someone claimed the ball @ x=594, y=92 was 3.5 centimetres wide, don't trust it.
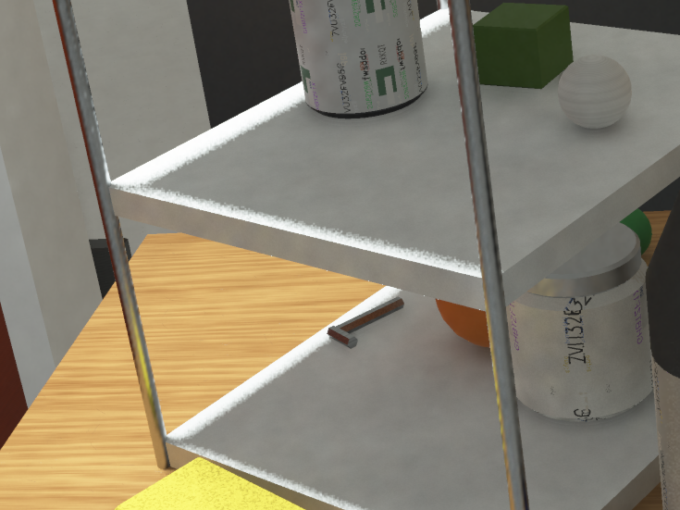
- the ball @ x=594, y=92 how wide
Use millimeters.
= 39
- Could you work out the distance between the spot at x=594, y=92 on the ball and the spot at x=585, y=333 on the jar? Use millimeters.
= 137
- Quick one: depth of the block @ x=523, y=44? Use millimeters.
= 960
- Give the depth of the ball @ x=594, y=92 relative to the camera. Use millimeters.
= 878
